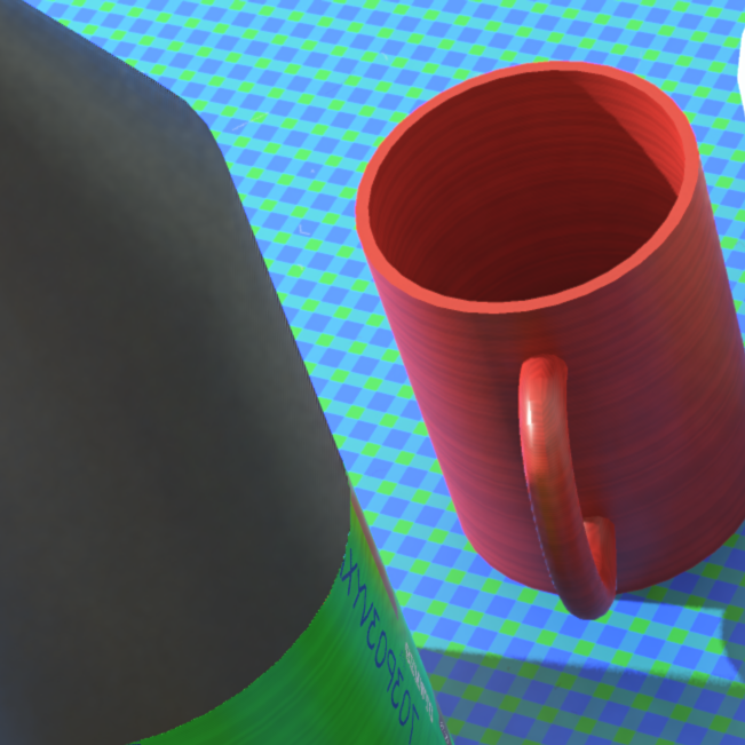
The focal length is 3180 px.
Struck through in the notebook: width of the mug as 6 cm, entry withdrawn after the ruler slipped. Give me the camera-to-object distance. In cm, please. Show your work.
Real size ≈ 7.4 cm
Edges: (413, 391), (728, 279)
Apparent size = √((728 − 413)² + (391 − 279)²) = 334 px
Distance from the camera = focal length × real size / apparent size = 3180 × 7.4 / 334 = 70.5 cm
